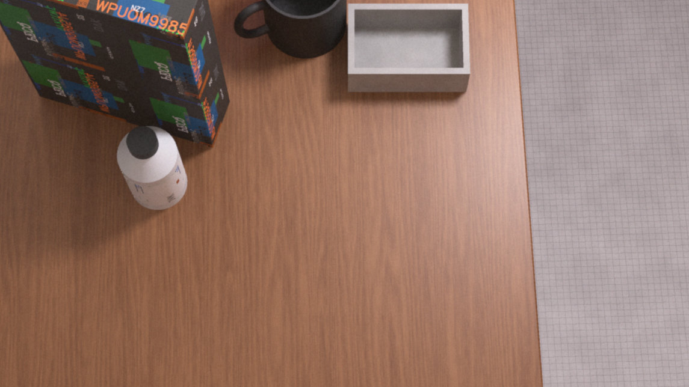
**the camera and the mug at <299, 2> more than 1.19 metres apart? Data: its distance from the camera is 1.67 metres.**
Yes

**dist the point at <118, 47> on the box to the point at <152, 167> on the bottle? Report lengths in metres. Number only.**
0.15

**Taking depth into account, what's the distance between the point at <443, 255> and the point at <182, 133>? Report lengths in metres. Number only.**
0.34

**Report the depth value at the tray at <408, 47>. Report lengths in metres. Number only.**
1.65

